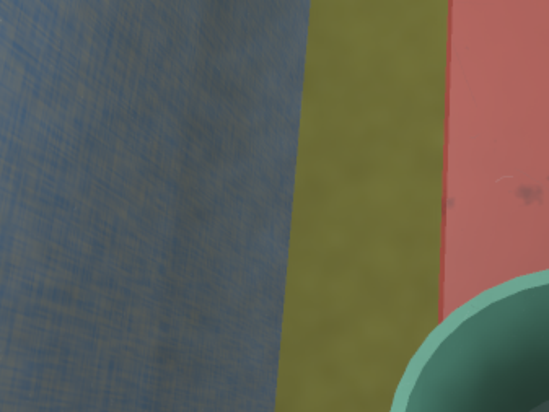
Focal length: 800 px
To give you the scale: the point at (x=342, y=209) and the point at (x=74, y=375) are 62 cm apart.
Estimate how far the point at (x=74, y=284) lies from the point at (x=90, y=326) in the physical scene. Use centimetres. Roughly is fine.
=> It comes to 5 cm.
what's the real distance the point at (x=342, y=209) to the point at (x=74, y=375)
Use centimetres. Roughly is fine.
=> 62 cm, going by the figure you gave.
